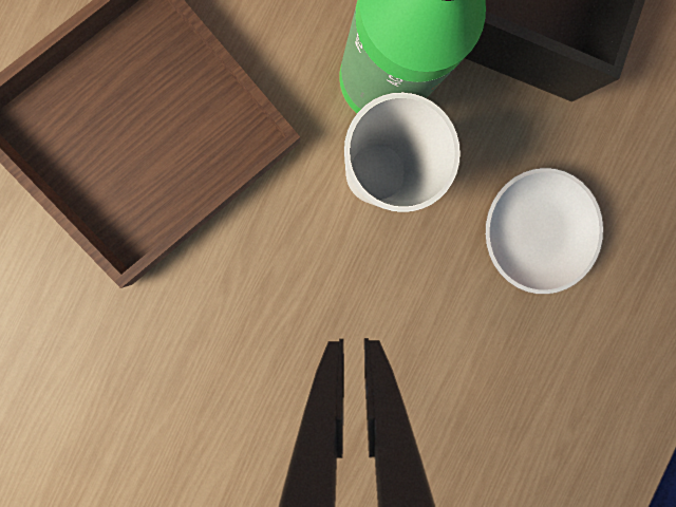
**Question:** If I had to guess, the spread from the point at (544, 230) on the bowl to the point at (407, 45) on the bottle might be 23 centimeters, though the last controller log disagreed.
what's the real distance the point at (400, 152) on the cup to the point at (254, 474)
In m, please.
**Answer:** 0.261

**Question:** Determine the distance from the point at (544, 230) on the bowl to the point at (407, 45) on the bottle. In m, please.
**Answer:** 0.2

